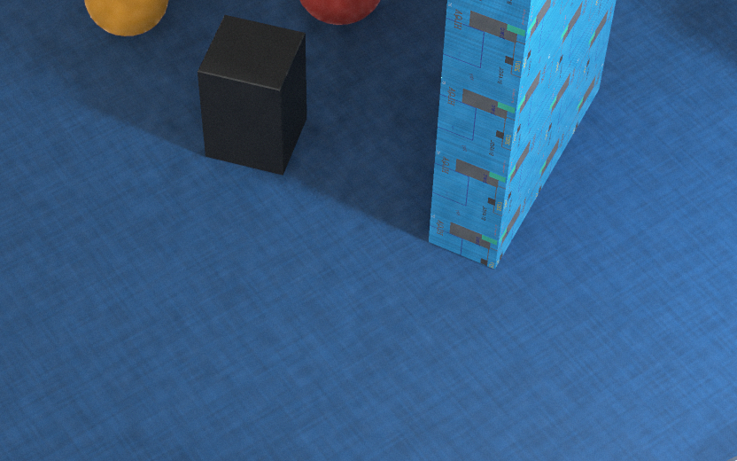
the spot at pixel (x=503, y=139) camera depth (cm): 107
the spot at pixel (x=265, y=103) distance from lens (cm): 116.8
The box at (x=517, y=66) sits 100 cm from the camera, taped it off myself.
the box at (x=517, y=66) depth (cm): 100
